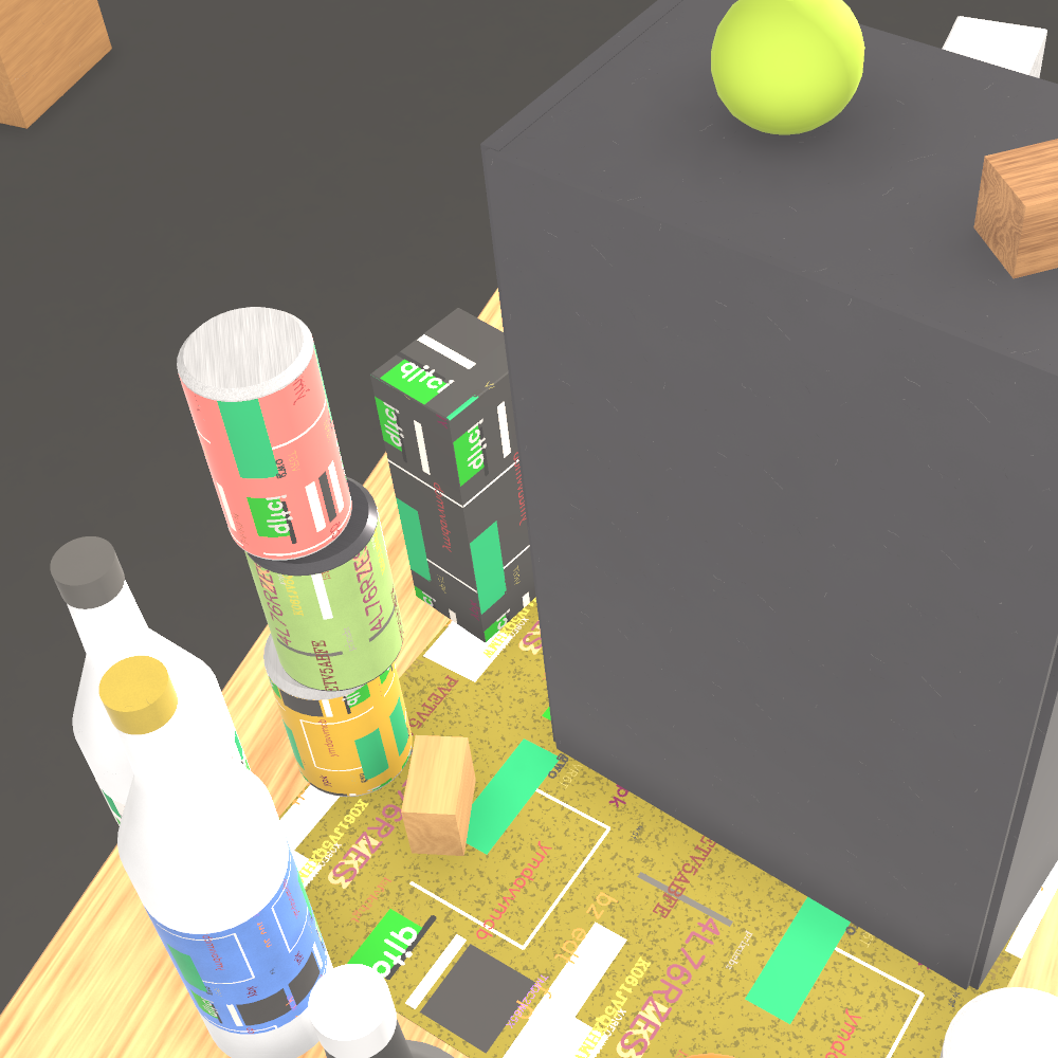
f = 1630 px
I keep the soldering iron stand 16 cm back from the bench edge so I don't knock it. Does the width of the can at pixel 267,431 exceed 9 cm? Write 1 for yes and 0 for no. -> 0
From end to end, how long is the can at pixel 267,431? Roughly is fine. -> The true length of the can at pixel 267,431, not its pixel size, is 13 cm.
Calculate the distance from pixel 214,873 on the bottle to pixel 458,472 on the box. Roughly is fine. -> Going straight from pixel 214,873 on the bottle to pixel 458,472 on the box covers 30 cm.
